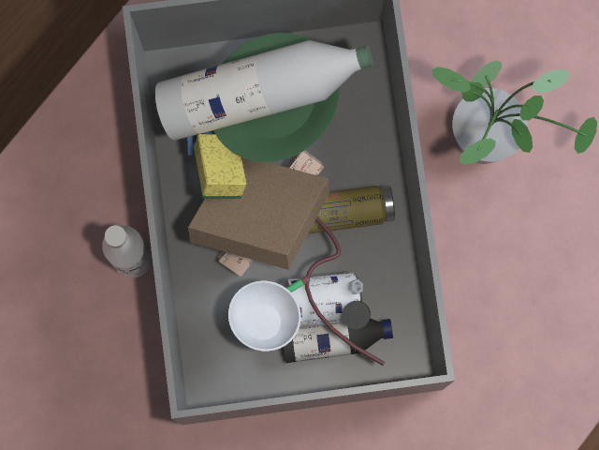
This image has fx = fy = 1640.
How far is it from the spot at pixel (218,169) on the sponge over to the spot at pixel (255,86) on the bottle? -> 0.14m
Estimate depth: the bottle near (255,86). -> 2.31m
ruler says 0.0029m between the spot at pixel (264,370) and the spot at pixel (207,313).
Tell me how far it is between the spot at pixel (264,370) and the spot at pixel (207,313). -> It looks closer to 0.12m, so I'd double-check that 0.0029m.
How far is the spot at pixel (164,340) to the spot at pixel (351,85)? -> 0.55m
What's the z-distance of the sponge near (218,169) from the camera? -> 2.37m
